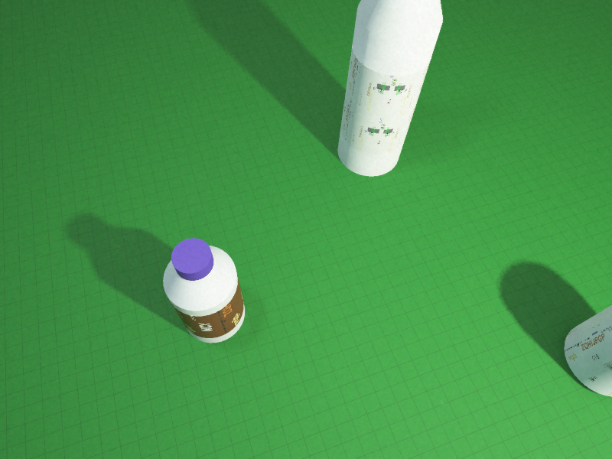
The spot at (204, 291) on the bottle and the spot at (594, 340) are 33.3 centimeters apart.
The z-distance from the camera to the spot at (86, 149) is 54.7 centimeters.
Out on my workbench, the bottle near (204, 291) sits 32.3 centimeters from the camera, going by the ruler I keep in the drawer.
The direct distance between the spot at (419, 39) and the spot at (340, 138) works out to 15.3 centimeters.
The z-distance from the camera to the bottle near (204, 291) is 32.3 centimeters.
